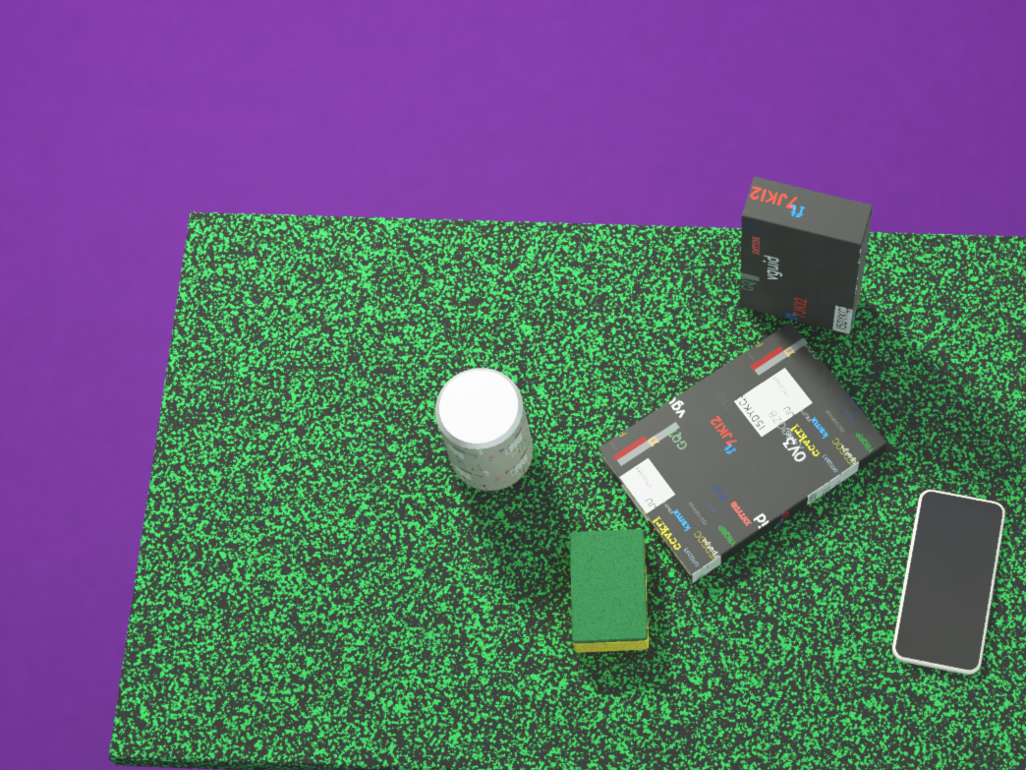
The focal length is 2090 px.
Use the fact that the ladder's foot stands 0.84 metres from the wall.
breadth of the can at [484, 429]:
0.07 metres
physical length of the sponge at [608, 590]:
0.1 metres
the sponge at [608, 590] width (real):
0.06 metres
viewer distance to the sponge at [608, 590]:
1.77 metres
